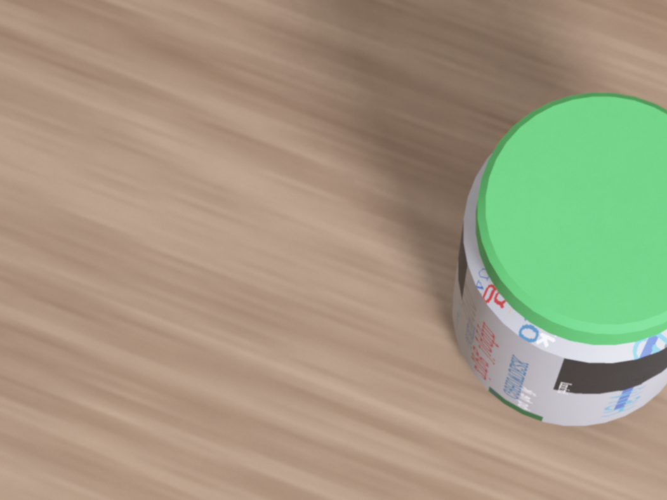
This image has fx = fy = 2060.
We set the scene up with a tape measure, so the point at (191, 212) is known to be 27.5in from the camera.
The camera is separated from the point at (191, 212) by 27.5in.
